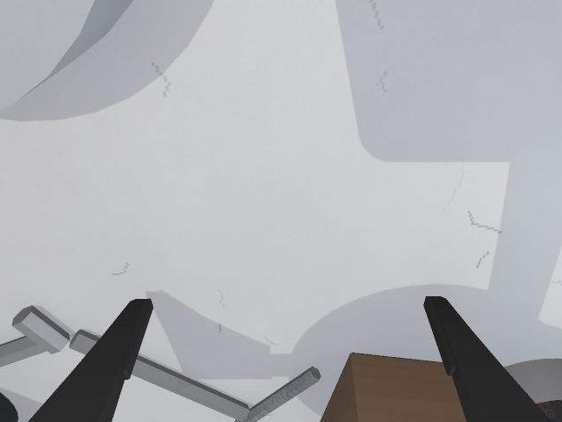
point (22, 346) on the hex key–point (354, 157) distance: 4.8 inches
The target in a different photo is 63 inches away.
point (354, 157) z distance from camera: 3.8 inches
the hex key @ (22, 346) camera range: 5.4 inches
